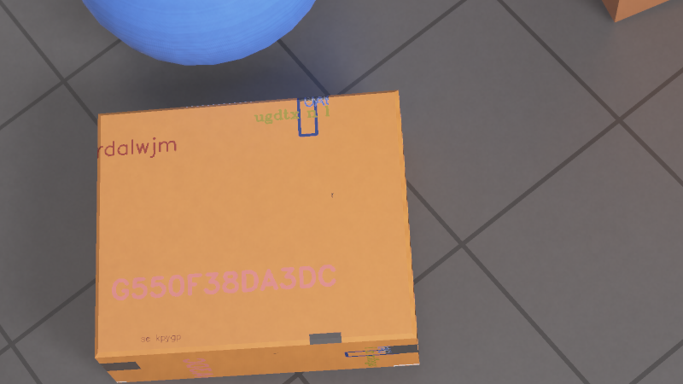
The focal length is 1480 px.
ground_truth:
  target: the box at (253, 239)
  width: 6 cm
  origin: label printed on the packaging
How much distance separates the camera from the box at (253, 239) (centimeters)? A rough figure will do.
28
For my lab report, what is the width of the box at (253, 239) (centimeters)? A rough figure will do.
6
